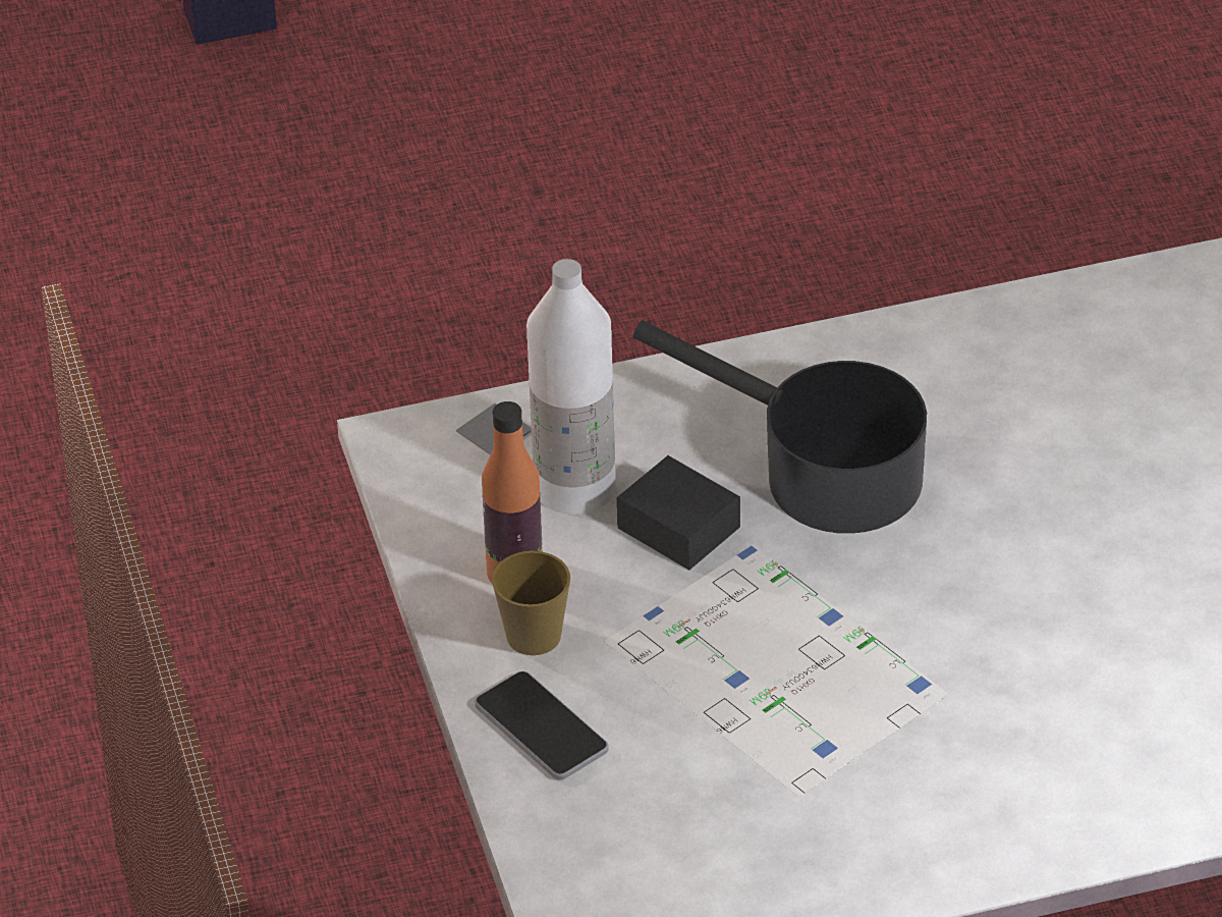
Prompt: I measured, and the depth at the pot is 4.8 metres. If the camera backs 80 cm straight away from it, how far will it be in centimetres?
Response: 560 cm

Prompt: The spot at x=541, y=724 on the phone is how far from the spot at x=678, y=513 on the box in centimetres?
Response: 27 cm

